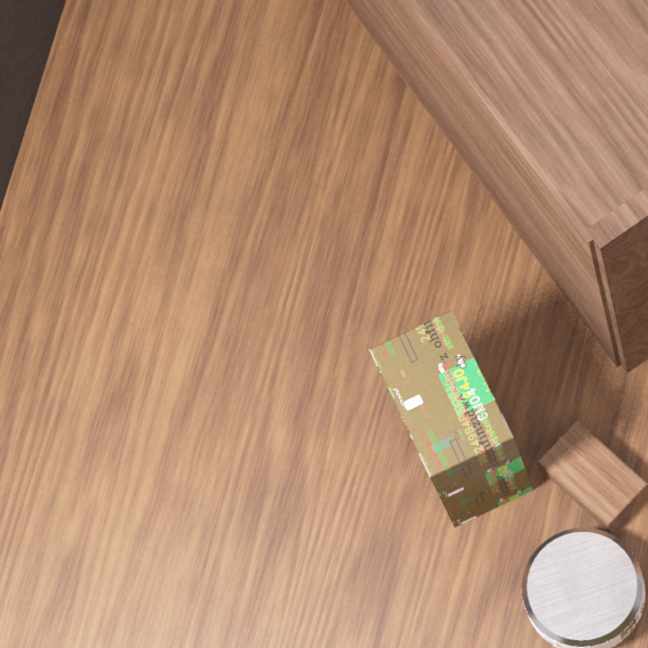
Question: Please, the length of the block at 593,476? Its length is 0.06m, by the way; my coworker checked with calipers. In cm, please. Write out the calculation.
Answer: Actual size ≈ 6.0 cm (your figure)
There's nothing to calculate: the length is 6.0 cm.
